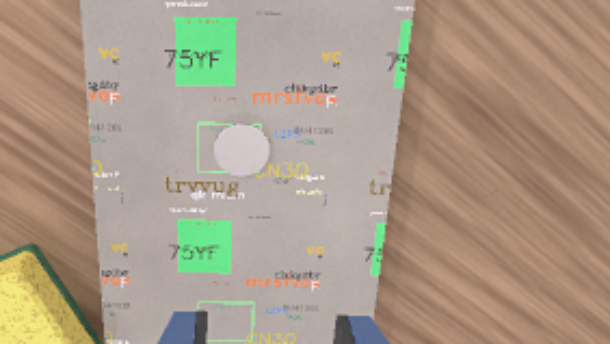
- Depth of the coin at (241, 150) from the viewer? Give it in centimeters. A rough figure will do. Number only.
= 25
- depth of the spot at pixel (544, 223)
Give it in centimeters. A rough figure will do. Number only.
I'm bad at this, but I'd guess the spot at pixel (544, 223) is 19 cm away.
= 29
